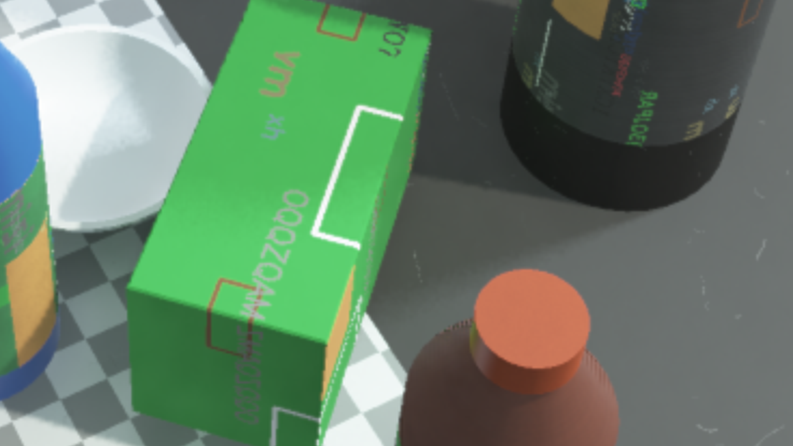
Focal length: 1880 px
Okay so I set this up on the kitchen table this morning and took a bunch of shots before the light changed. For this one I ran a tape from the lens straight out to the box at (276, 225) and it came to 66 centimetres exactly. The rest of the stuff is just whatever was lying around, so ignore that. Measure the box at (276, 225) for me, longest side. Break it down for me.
Distance from the camera ~ 66.0 cm (given)
Opposite edges: (204, 429), (339, 8)
Apparent size = sqrt((339 - 204)**2 + (429 - 8)**2) = 442 px
Physical size = distance from the camera * apparent size / focal length = 66.0 * 442 / 1880 = 15.5 cm
